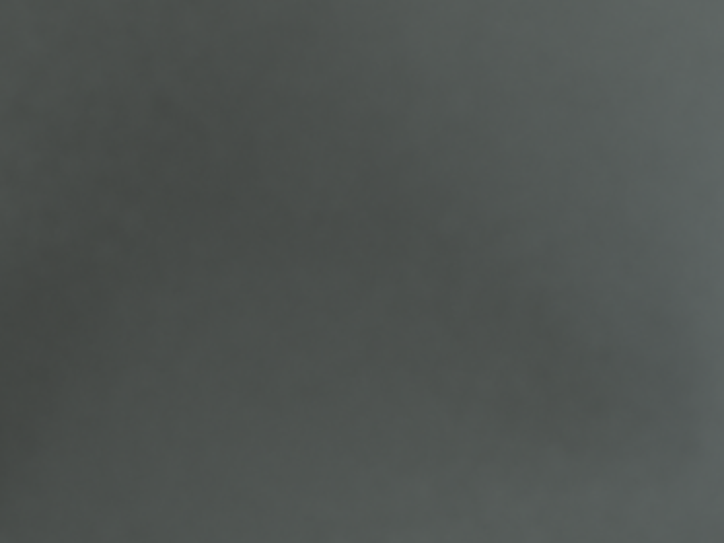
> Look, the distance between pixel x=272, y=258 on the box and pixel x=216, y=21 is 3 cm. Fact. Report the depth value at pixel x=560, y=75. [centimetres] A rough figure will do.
around 13 cm
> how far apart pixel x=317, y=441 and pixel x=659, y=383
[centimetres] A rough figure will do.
around 5 cm
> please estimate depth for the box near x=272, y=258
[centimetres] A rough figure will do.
around 13 cm
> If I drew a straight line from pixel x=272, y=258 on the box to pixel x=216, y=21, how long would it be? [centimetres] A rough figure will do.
3 cm
